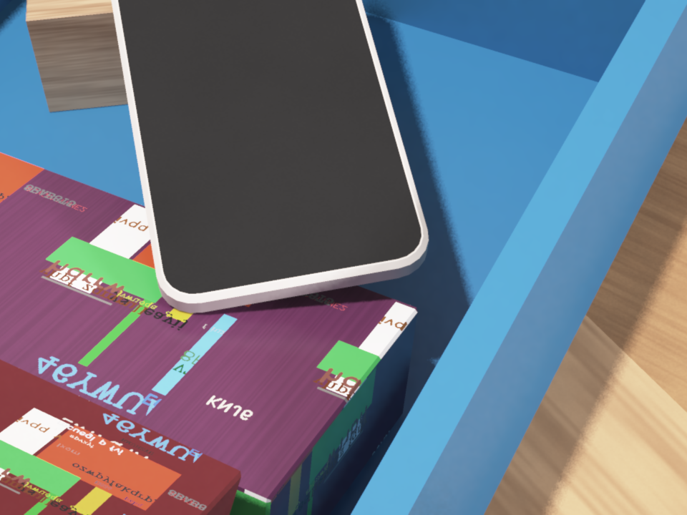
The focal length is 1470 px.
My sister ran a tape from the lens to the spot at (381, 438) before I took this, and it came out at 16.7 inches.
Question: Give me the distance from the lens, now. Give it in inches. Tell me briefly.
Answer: It's 16.7 inches away.

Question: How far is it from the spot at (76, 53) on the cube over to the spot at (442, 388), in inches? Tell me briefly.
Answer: 8.6 inches

